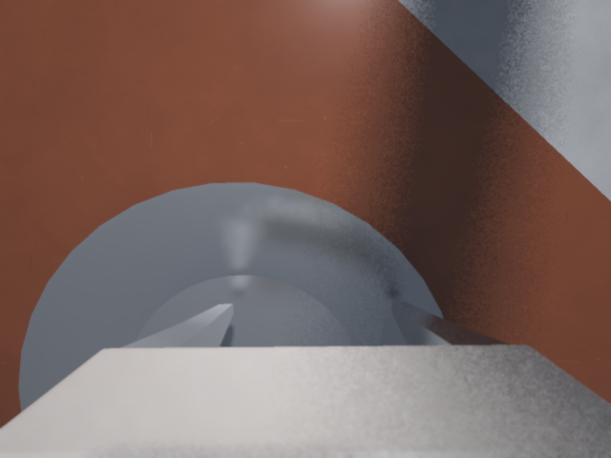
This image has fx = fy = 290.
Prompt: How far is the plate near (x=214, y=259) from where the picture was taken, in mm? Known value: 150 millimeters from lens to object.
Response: 150 millimeters

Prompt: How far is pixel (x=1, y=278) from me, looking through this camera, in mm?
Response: 158 millimeters

